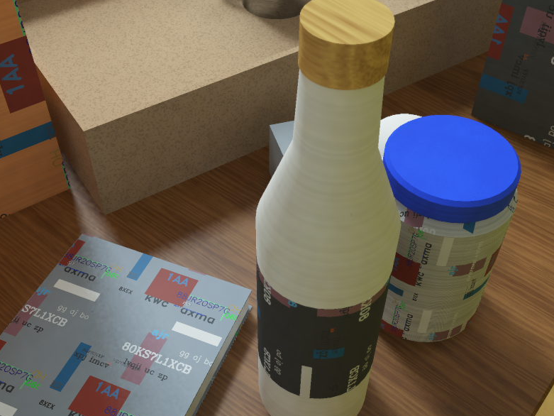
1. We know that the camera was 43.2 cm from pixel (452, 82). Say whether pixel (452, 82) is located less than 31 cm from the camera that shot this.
No.
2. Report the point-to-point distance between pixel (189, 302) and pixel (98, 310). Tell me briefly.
Straight line: 3.9 cm.
